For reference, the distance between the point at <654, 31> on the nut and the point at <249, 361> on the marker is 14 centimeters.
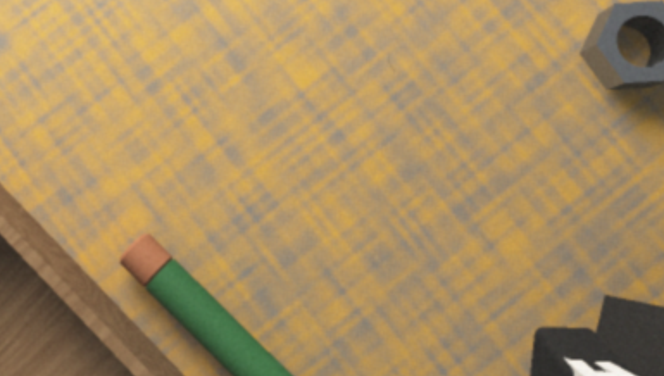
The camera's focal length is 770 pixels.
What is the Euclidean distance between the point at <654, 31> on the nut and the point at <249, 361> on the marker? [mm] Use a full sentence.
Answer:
A string stretched from the point at <654, 31> on the nut to the point at <249, 361> on the marker would measure 140 millimetres.
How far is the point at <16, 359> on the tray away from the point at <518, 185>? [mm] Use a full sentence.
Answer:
The direct distance between the point at <16, 359> on the tray and the point at <518, 185> works out to 144 millimetres.
